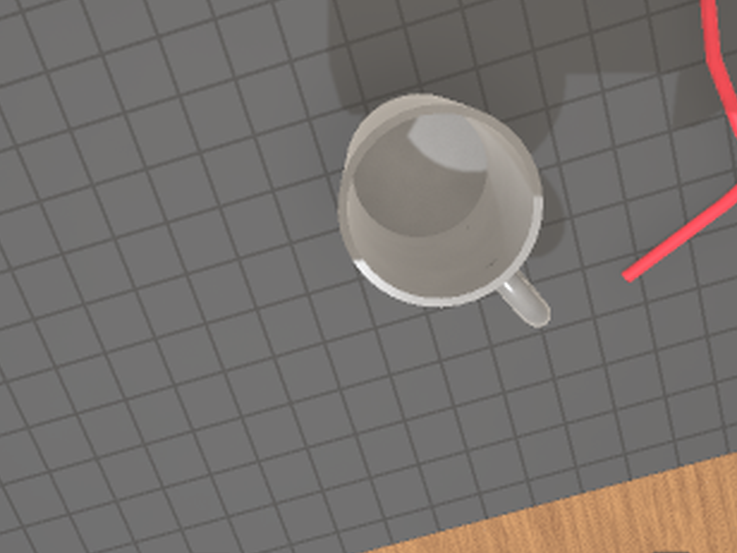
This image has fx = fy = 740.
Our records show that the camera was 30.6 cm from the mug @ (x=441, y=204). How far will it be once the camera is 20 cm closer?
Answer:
10.6 cm.
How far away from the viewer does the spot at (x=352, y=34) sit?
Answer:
29.1 cm.
